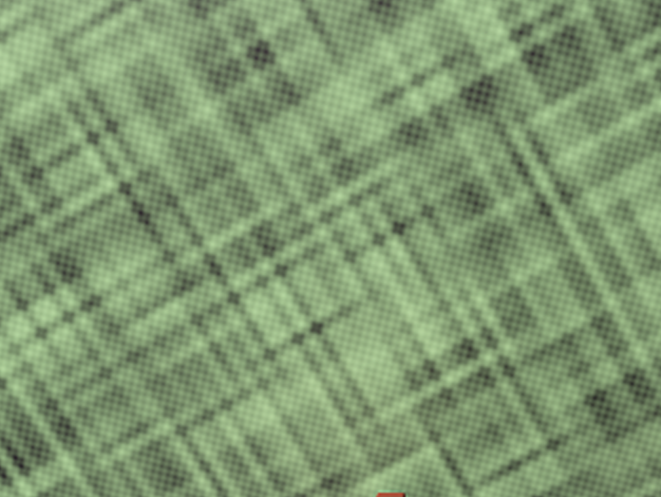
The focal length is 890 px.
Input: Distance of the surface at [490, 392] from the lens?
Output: around 14.6 cm
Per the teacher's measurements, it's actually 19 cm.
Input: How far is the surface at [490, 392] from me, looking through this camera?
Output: 19 cm
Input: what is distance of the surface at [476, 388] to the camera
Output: around 19.1 cm
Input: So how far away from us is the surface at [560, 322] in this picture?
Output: around 18.5 cm
